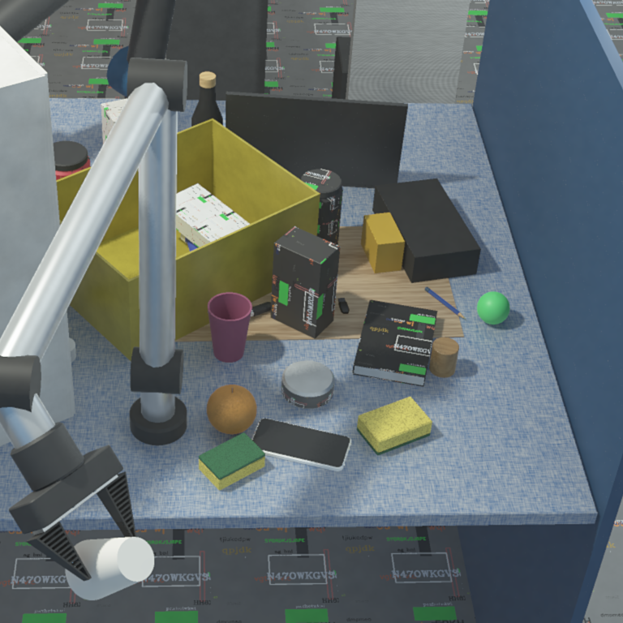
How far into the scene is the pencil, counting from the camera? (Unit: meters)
Approx. 2.28 m.
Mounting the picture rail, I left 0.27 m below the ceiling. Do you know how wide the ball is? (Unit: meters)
Approx. 0.05 m.
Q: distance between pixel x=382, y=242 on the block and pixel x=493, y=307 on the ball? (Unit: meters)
Approx. 0.23 m.
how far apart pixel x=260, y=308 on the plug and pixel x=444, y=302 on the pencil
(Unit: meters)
Approx. 0.33 m.
